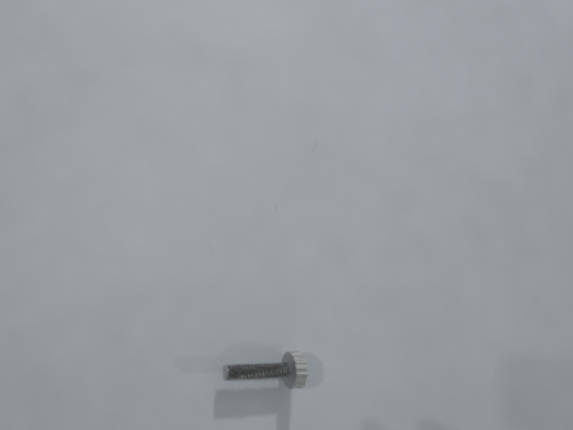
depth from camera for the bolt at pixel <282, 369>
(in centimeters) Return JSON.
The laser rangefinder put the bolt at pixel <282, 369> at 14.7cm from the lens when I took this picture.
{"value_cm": 14.7}

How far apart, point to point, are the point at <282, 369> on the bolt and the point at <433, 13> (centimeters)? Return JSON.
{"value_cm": 15.8}

